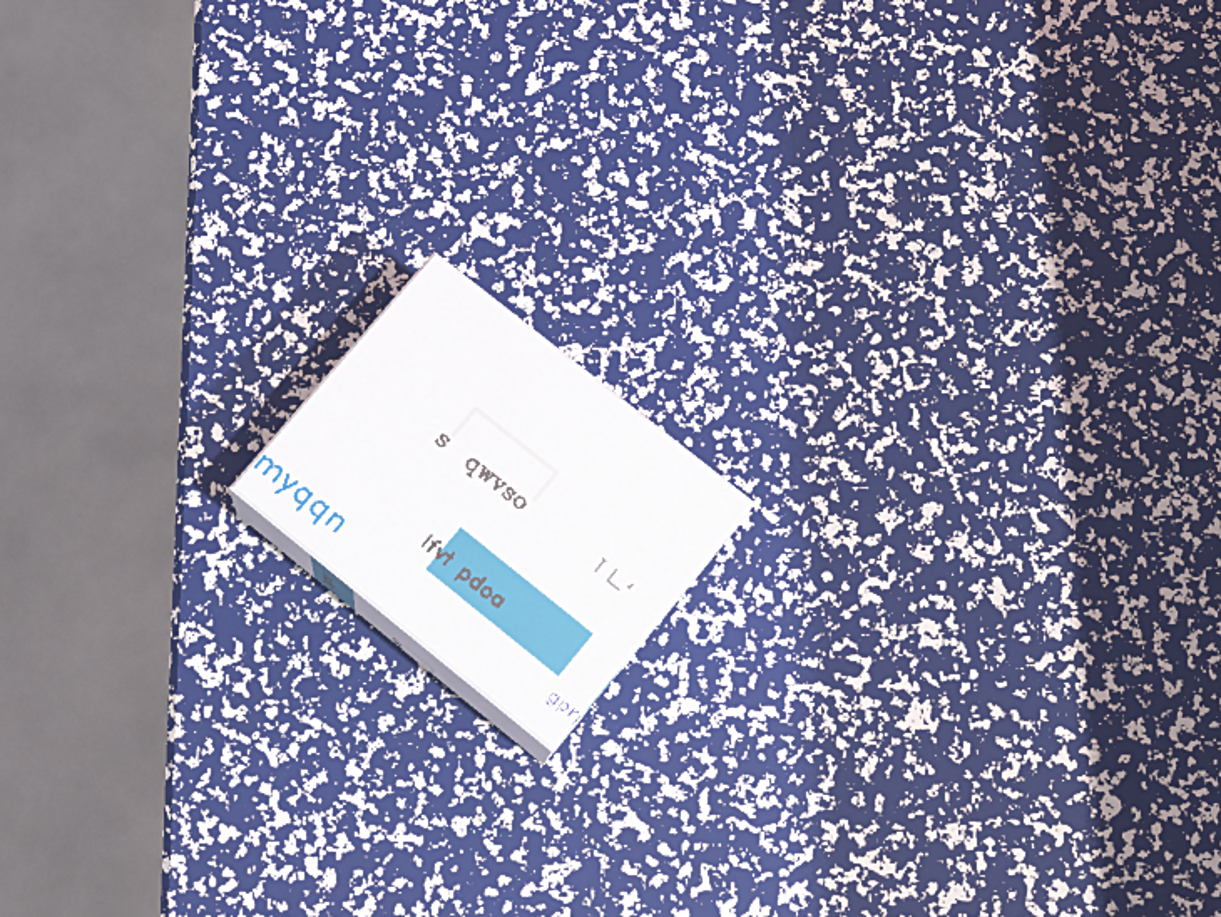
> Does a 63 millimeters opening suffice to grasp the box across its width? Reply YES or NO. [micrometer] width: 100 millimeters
NO
